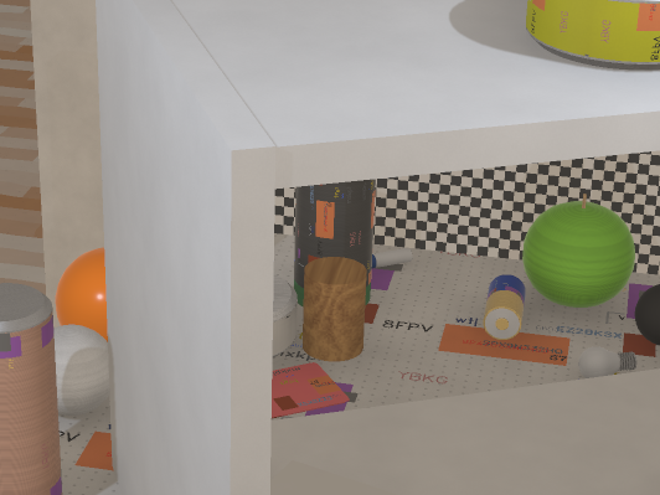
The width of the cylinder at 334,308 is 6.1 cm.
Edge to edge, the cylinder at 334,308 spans 6.1 cm.
